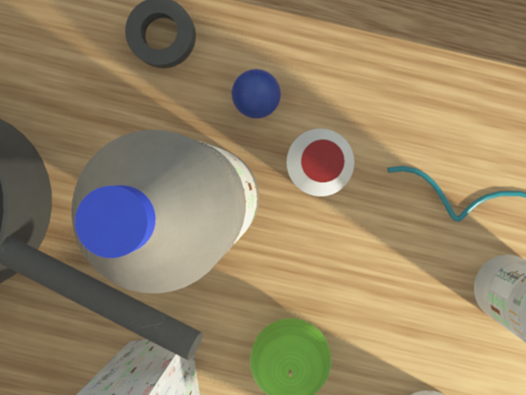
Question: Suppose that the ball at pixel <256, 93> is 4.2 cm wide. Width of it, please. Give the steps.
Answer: True size = 4.2 cm (your figure)
So the width is 4.2 cm.
